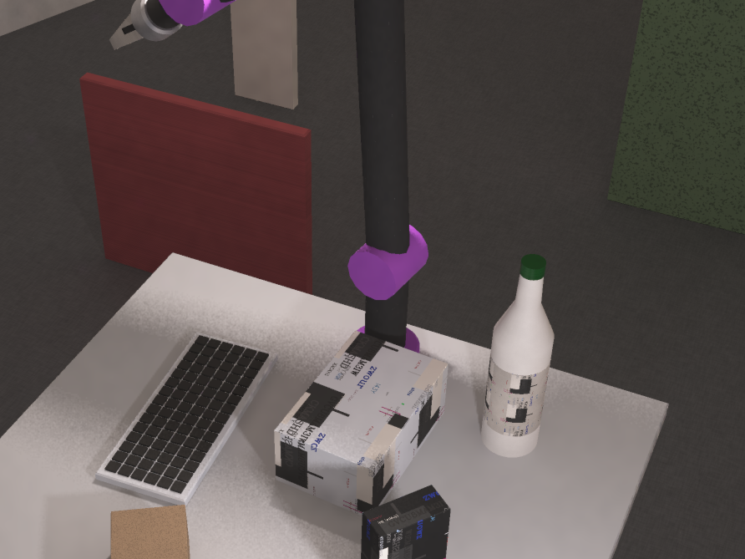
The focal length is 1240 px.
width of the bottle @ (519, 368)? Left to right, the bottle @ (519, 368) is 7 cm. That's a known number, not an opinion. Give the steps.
Physical size ≈ 7.0 cm (given)
Answer: 7.0 cm
